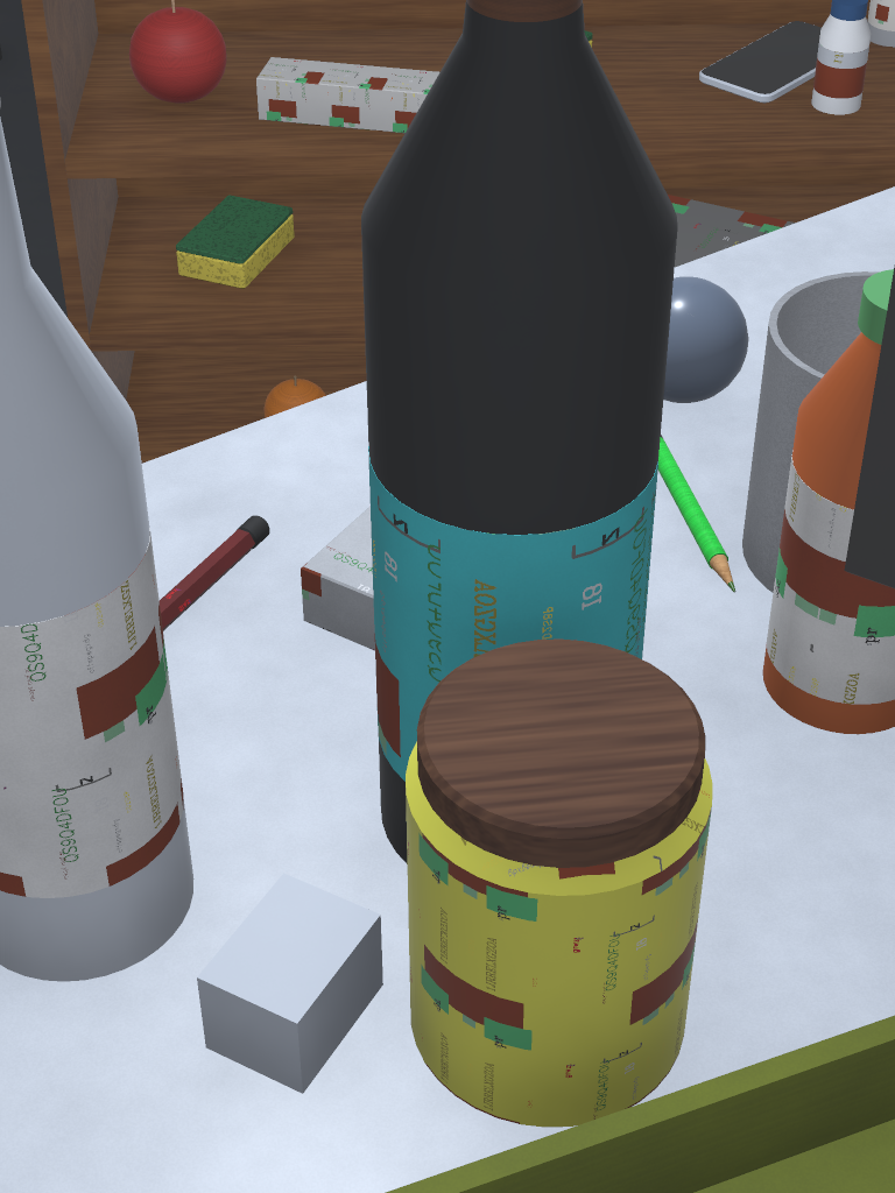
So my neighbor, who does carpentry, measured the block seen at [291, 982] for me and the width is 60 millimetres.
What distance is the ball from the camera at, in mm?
About 1030 millimetres
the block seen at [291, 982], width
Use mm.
60 millimetres
